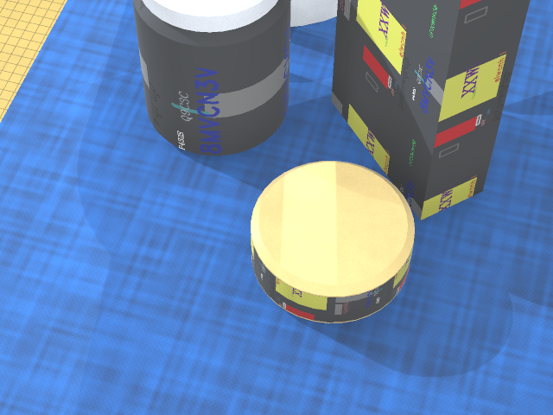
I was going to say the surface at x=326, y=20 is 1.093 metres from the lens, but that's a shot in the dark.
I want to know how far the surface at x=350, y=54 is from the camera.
0.654 metres
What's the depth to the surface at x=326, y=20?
0.747 metres
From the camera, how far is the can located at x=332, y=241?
0.609 metres
